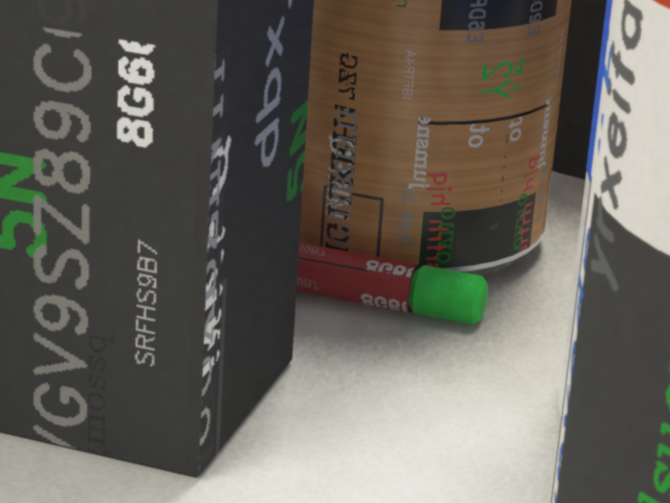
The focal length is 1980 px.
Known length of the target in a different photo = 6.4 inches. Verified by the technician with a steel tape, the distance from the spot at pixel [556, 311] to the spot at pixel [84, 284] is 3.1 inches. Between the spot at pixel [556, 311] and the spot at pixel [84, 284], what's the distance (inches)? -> 3.1 inches
